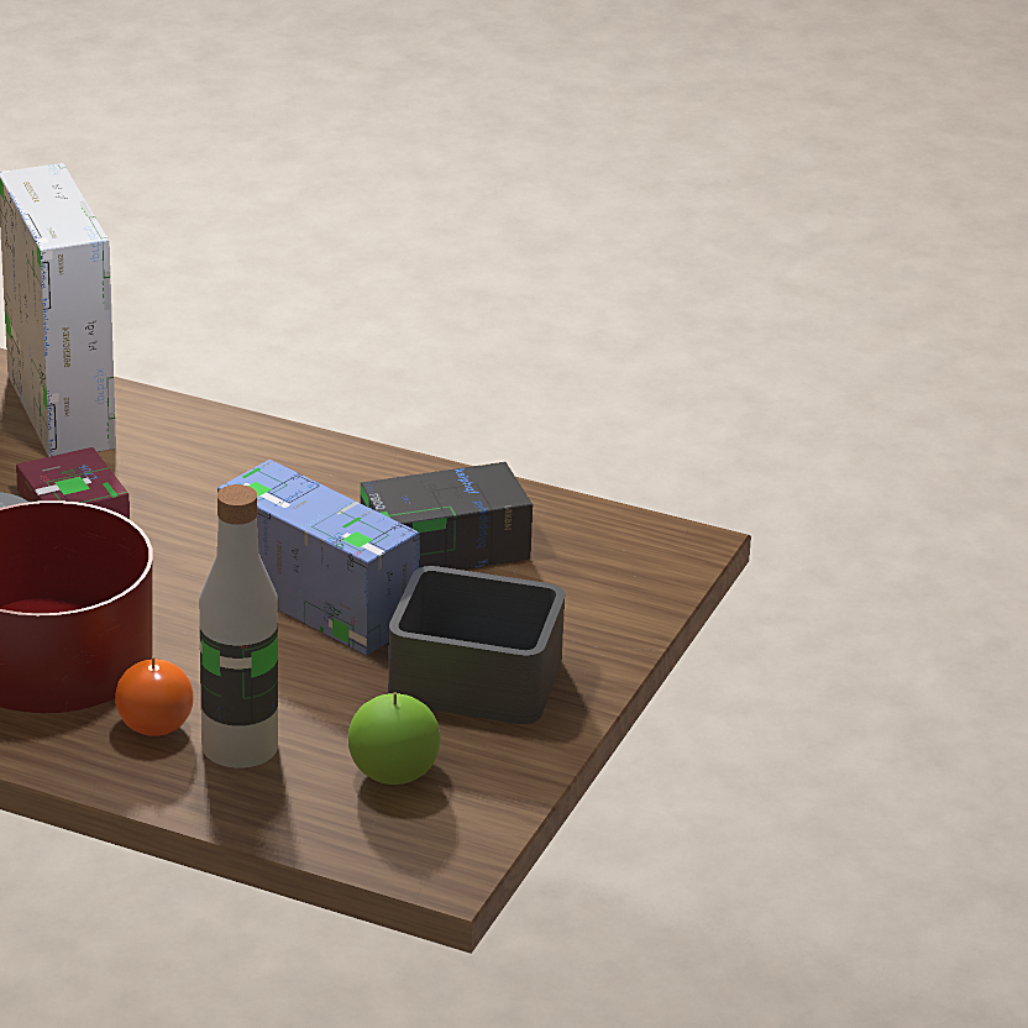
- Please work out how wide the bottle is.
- ~0.06 m
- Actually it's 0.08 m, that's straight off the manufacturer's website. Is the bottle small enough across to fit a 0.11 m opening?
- yes
